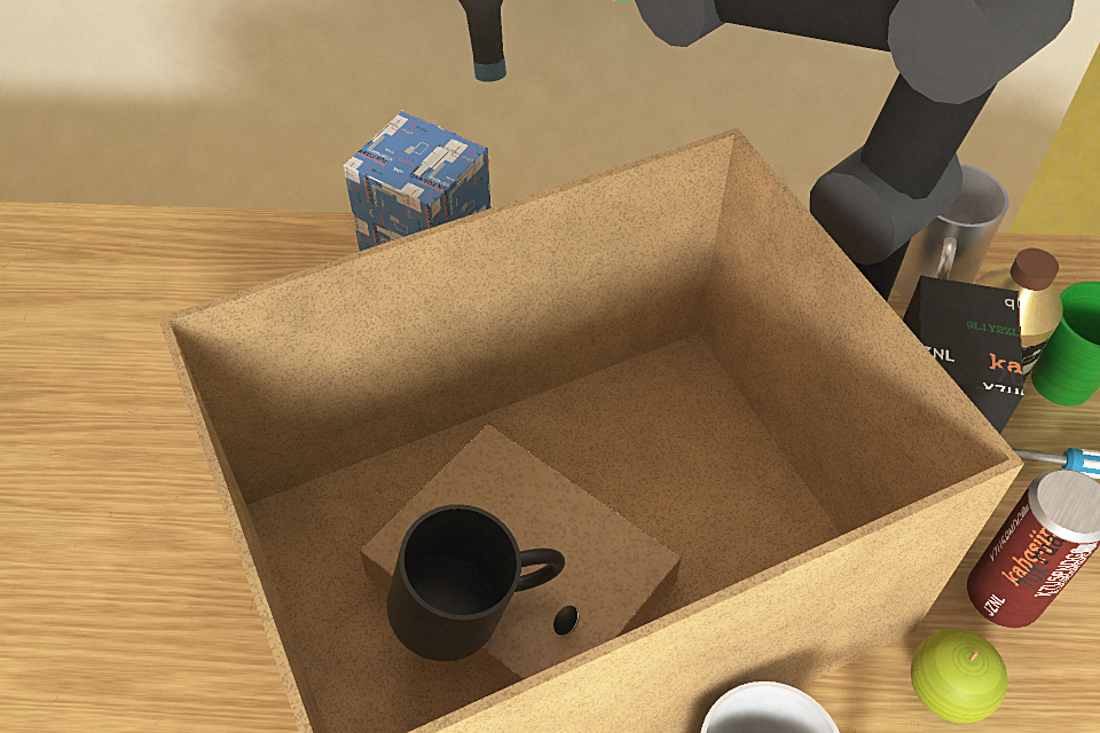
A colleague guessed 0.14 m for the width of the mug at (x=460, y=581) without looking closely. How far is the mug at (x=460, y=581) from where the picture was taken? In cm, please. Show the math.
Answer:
Real size ≈ 9.8 cm
Endpoints: (396, 634), (507, 528)
Apparent size = √((507 − 396)² + (634 − 528)²) = 153 px
Focal length ≈ 1120 px
Depth = focal length × real size ÷ apparent size = 1120 × 9.8 ÷ 153 = 71.7 cm
